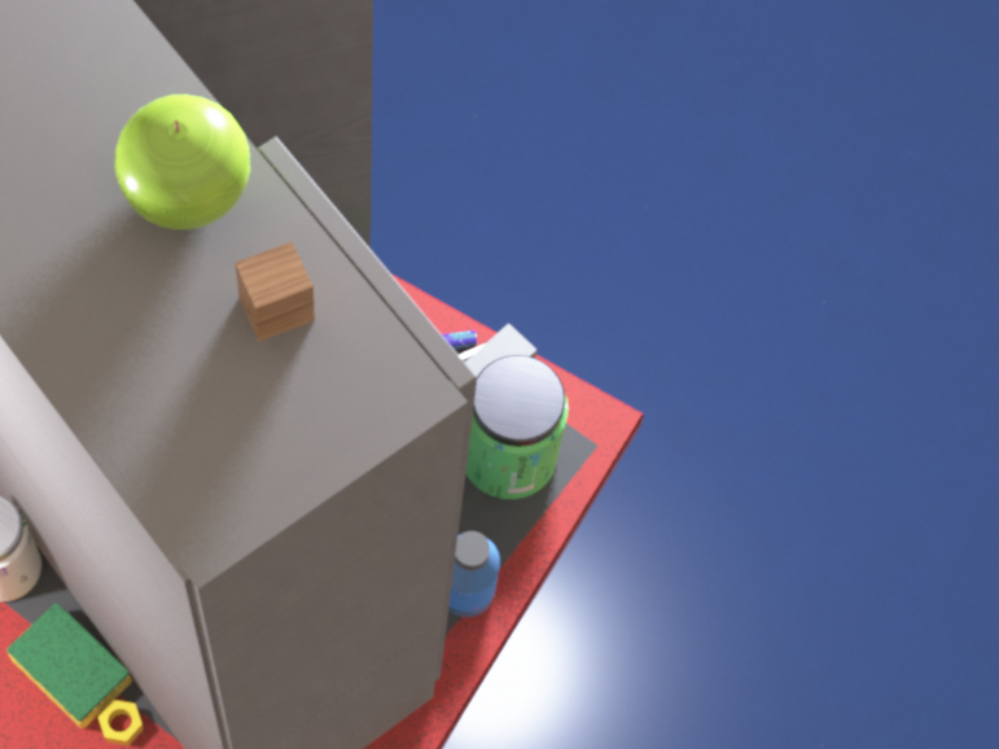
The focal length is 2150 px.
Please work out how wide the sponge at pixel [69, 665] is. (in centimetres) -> roughly 6 centimeters
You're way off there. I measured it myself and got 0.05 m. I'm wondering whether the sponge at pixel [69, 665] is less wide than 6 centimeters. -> yes
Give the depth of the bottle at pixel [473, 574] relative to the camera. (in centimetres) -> roughly 147 centimeters
